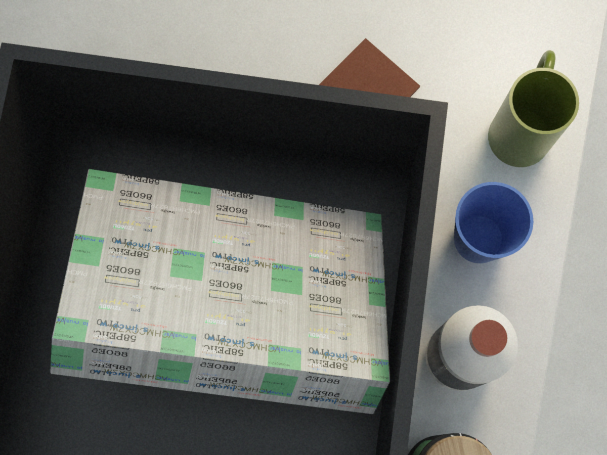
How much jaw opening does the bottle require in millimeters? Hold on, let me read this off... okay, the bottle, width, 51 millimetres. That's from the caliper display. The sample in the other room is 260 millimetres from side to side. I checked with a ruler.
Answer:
51 millimetres
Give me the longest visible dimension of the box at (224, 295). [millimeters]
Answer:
217 millimetres
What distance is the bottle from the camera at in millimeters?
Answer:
665 millimetres
